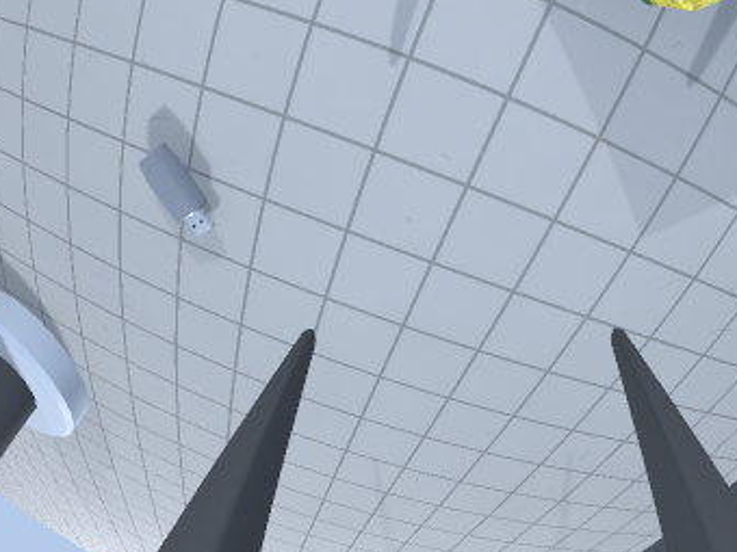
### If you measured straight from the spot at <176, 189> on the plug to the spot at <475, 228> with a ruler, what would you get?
Somewhere around 8.8 cm.

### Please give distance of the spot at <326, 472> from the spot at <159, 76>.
About 17.9 cm, straight-line.

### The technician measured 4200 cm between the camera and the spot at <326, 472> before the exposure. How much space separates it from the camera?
I think there's been a mix-up: it looks like 21.4 cm, not 4200 cm.

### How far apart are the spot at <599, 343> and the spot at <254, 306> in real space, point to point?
They're about 11.6 cm apart.

